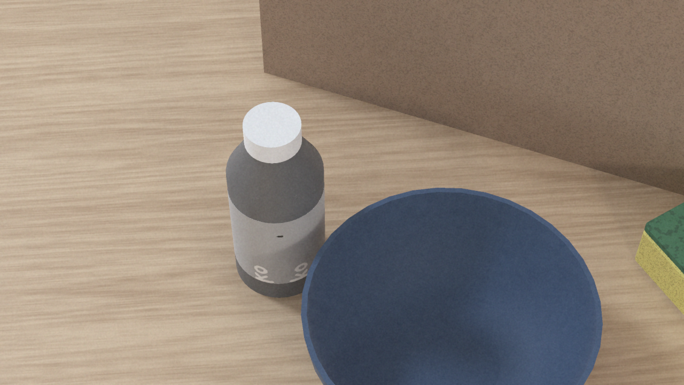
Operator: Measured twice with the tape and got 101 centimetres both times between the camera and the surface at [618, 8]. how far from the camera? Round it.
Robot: 101 centimetres
